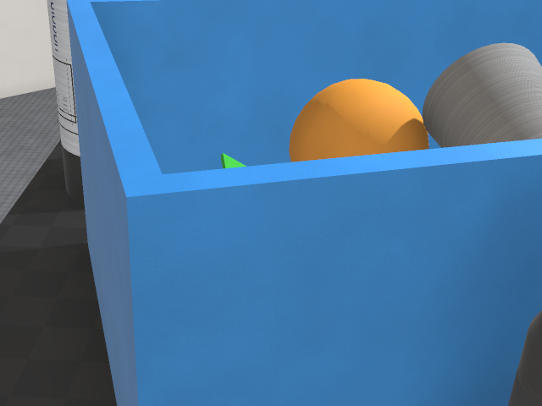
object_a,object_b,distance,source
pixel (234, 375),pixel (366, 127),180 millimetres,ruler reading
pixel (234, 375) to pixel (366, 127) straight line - 180 millimetres
